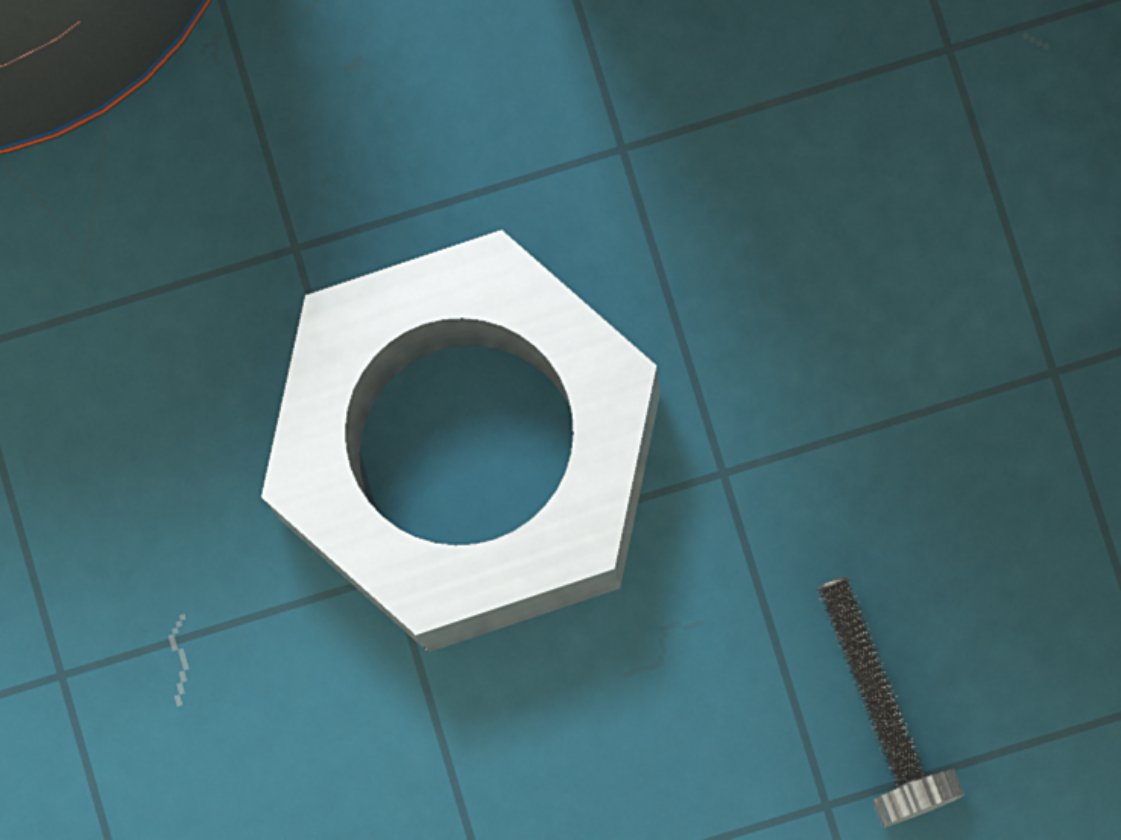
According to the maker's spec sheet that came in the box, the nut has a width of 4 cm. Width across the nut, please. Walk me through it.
Real span = 4.0 cm (your figure)
No estimate is needed, so the answer is 4.0 cm.
